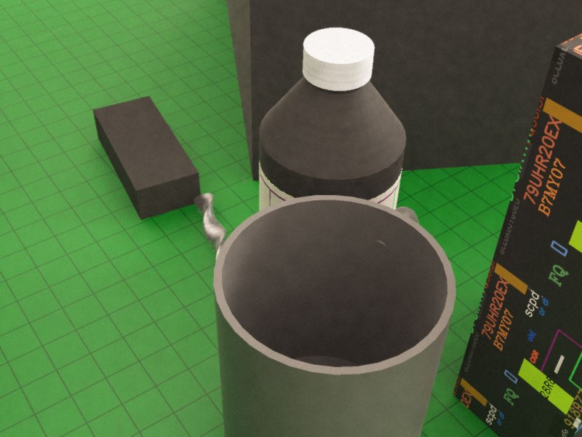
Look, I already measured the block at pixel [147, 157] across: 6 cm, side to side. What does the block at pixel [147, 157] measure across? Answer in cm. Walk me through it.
Actual span = 6.0 cm (as stated)
No estimate is needed, so the answer is 6.0 cm.
